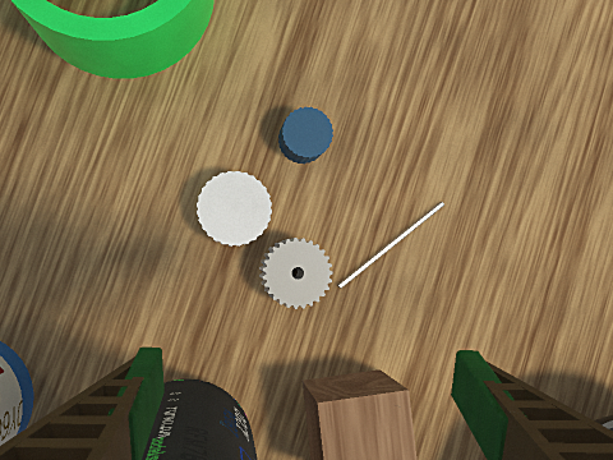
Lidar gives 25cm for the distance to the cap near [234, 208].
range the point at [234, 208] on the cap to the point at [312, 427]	11cm.
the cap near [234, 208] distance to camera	25cm.
